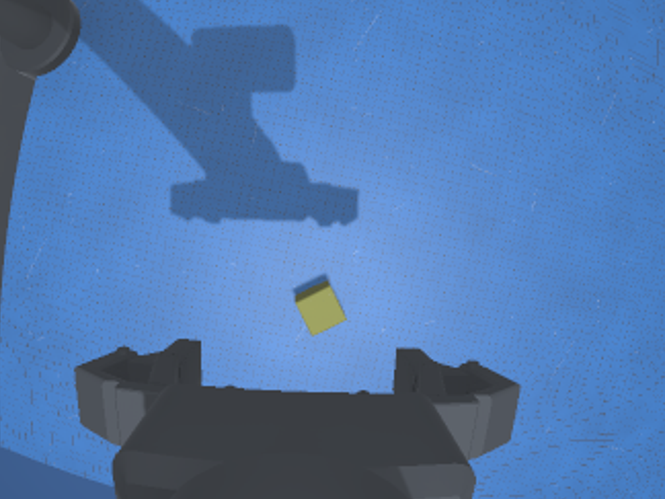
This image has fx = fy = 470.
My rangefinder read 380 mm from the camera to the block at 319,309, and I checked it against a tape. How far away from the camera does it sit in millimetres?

The stated value is 380 millimeters.

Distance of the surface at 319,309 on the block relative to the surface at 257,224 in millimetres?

I get 91 millimeters.

